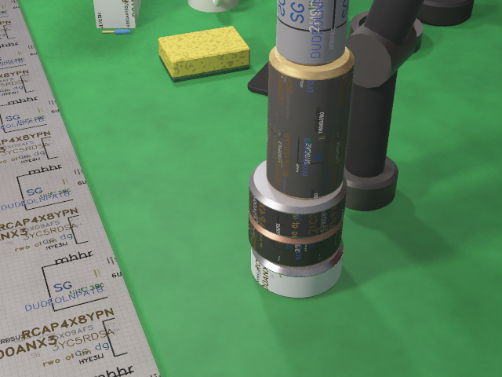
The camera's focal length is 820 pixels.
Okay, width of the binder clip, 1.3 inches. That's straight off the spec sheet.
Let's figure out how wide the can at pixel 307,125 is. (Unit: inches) Around 2.5 inches
